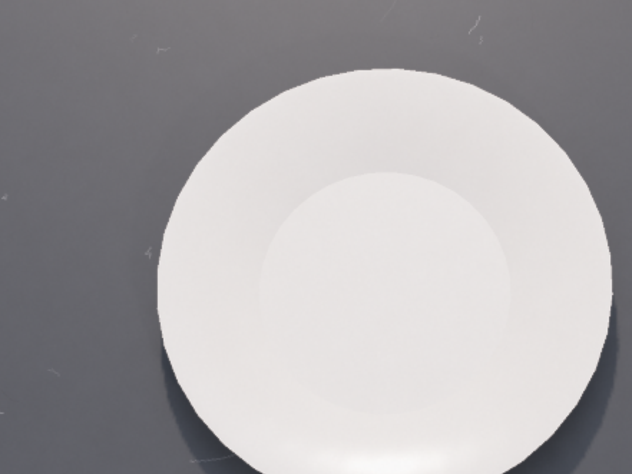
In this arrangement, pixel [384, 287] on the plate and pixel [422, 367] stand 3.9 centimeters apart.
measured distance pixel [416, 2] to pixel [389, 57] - 2.9 centimeters
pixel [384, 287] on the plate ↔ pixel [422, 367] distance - 3.9 centimeters
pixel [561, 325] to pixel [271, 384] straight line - 12.5 centimeters
